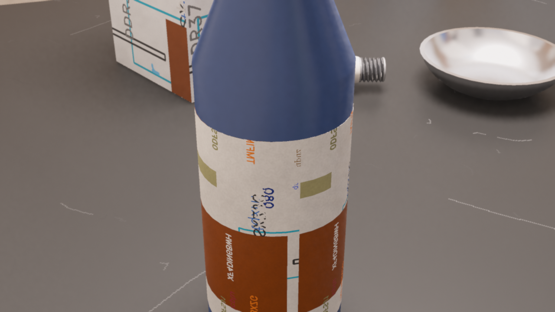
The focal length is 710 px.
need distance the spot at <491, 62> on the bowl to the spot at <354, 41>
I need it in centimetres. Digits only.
10.5
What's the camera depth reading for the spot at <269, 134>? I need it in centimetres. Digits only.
21.7
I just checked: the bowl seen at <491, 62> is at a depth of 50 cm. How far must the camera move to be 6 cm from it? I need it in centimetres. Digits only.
44
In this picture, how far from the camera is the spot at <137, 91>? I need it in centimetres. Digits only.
47.1
